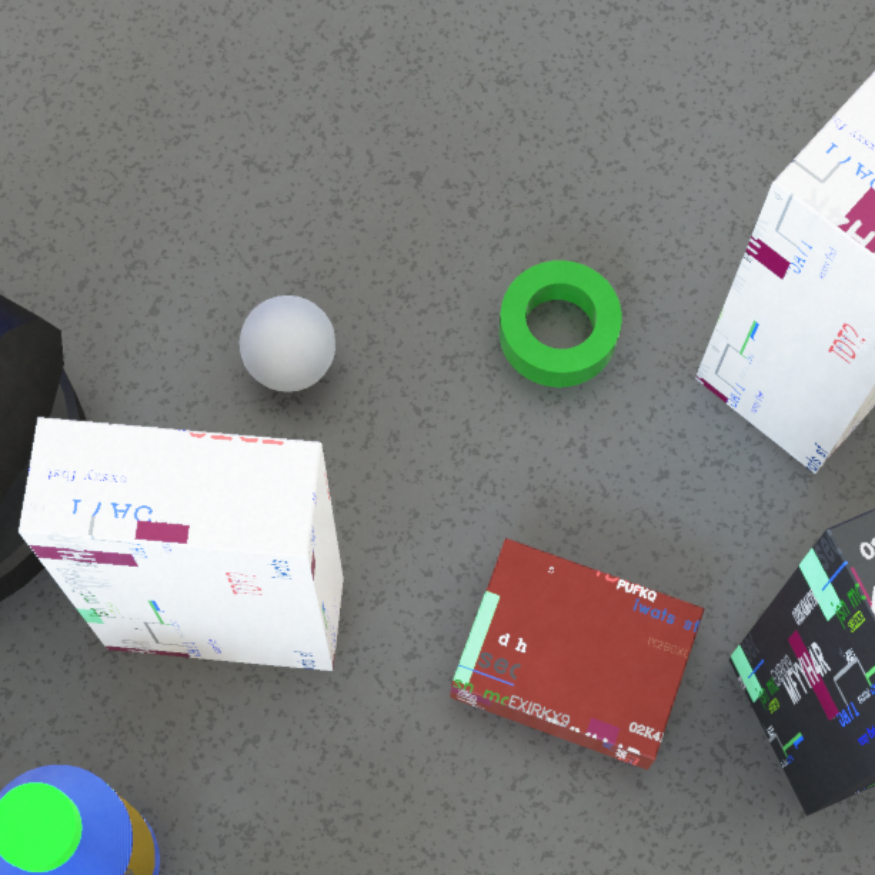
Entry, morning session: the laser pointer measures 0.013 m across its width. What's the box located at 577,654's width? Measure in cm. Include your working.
Distance from the camera ≈ 77.0 cm
Edge pixels: (477, 616), (677, 689)
Span in the image = √((677 - 477)² + (689 - 616)²) = 213 px
Focal length ≈ 1850 px
True span = distance from the camera × span in the image / focal length = 77.0 × 213 / 1850 = 8.9 cm
